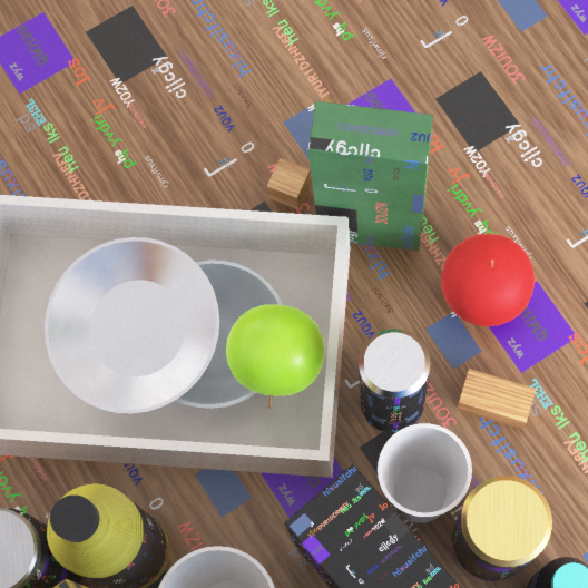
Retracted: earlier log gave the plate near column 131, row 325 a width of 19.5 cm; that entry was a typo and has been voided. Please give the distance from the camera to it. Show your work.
True span: about 14.0 cm
Edge pixels: (45, 325), (218, 325)
Apparent span = 218 - 45 = 173 px
Focal length: about 1270 px
Depth = focal length * true span / apparent span = 1270 * 14.0 / 173 = 102.8 cm
